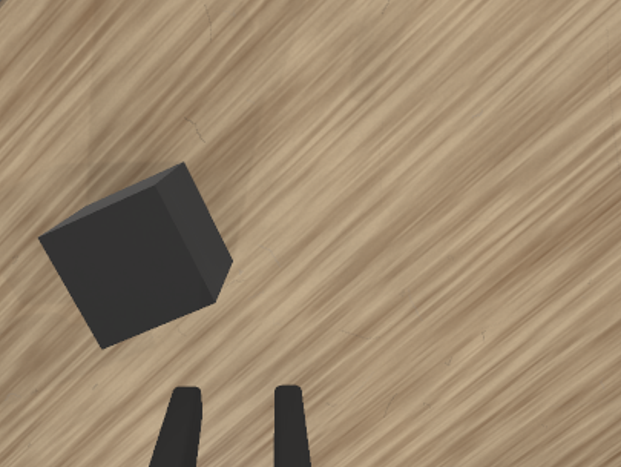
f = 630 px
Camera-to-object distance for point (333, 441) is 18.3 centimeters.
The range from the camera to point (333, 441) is 18.3 centimeters.
